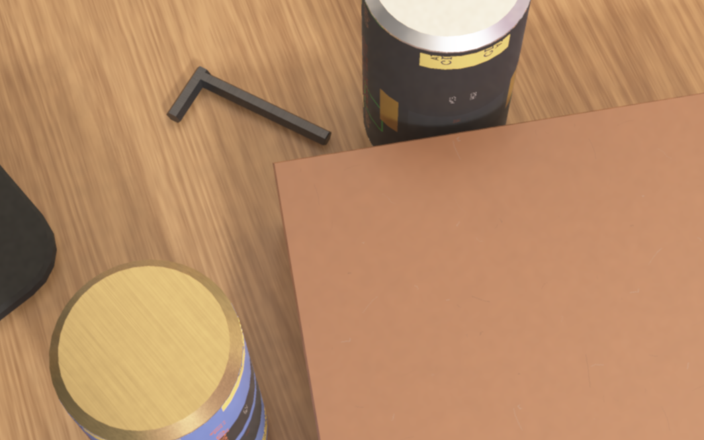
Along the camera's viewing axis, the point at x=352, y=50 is 63 centimeters out.
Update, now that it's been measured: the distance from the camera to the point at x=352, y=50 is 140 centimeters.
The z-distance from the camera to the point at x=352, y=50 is 140 centimeters.
